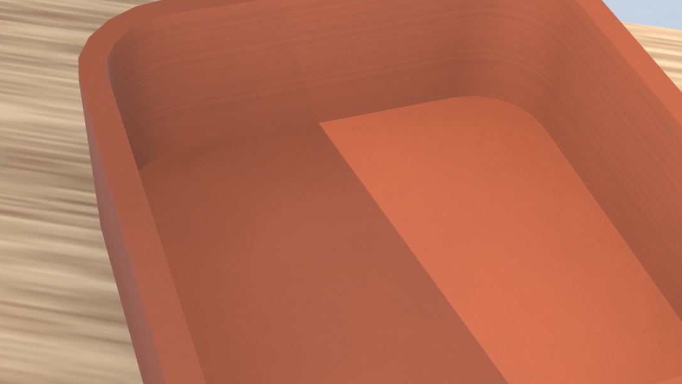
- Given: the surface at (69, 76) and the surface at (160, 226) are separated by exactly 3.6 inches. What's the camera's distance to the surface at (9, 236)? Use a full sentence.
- The camera sees the surface at (9, 236) at a depth of 14.4 inches.
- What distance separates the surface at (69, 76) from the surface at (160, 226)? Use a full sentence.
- Measured in 3D, the distance from the surface at (69, 76) to the surface at (160, 226) is 3.6 inches.
